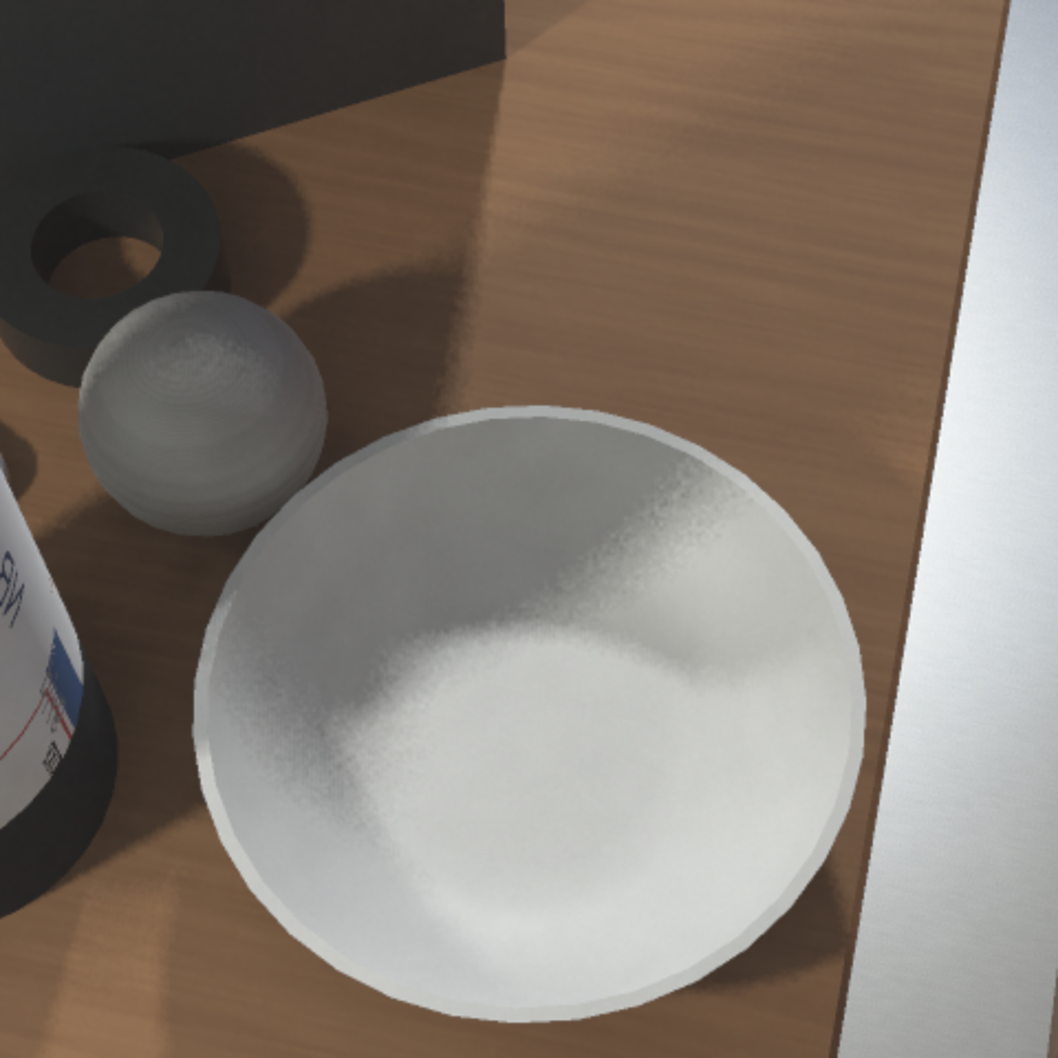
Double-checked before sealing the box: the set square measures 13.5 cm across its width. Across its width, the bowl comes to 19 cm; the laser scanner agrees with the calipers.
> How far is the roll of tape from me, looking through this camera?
72.6 cm.
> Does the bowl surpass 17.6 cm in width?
yes
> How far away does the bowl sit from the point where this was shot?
It's 65.1 cm away.
